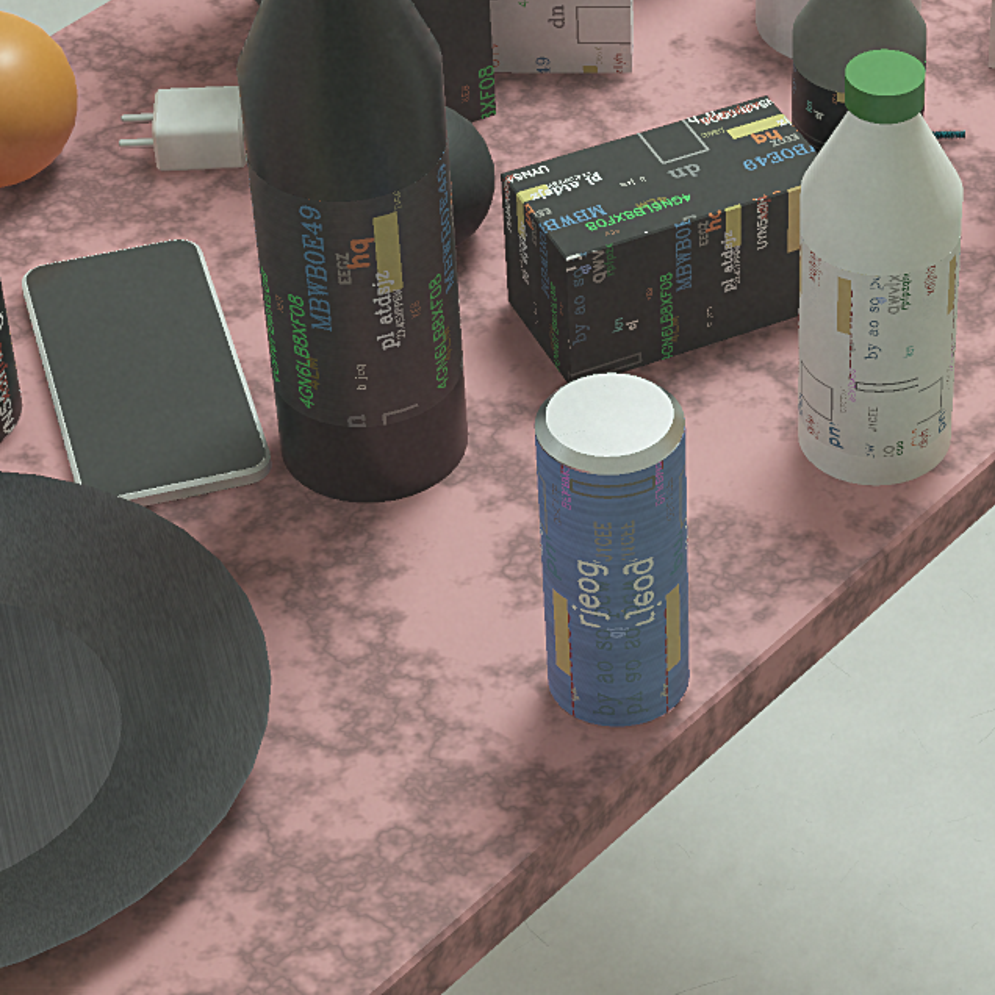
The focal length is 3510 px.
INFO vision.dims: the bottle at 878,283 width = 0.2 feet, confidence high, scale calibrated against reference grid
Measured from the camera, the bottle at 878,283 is 4.4 feet away.
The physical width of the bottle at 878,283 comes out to 0.2 feet.
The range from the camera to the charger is 5.1 feet.
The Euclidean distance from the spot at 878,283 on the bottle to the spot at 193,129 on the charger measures 1.2 feet.
